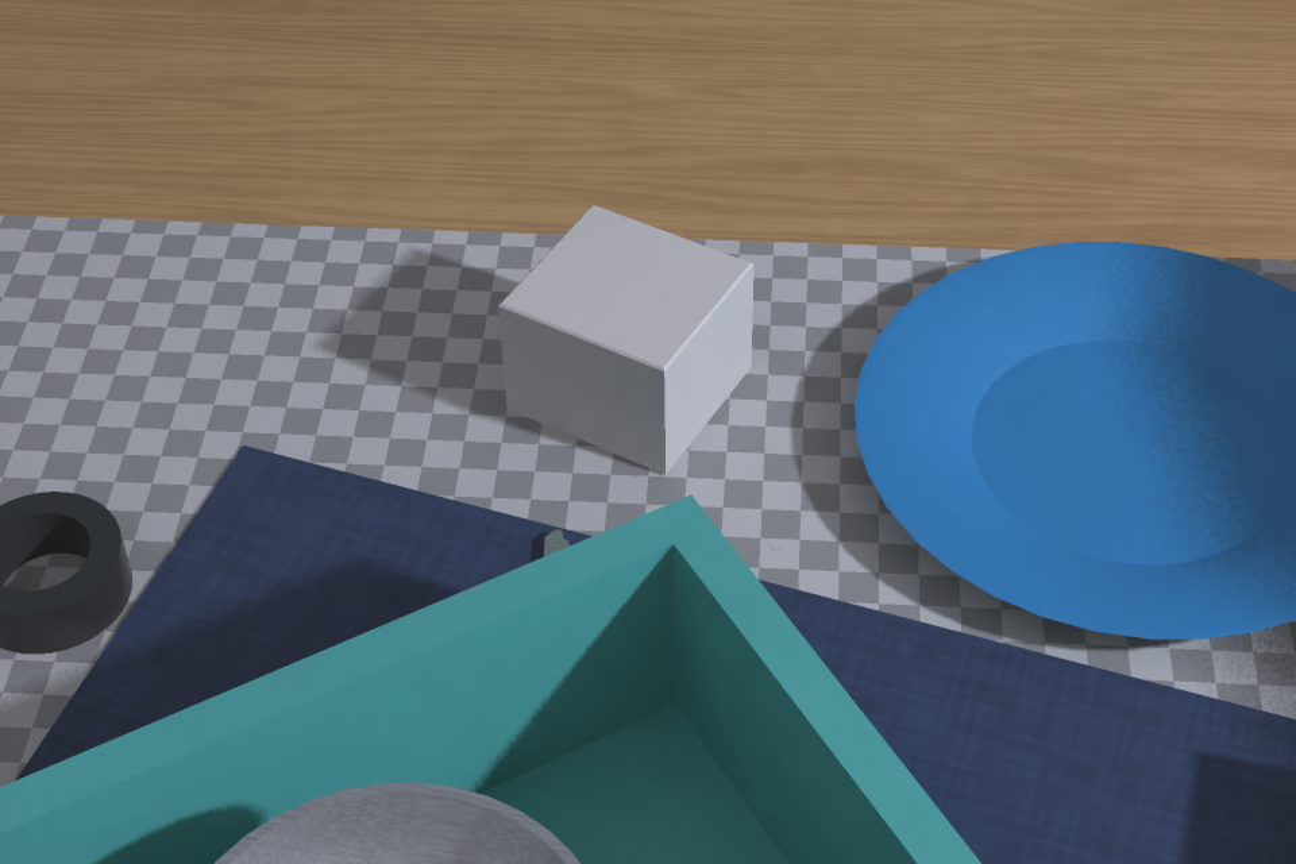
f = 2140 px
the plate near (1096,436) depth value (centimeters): 71.3
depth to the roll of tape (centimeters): 65
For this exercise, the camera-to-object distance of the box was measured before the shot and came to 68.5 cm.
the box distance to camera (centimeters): 68.5
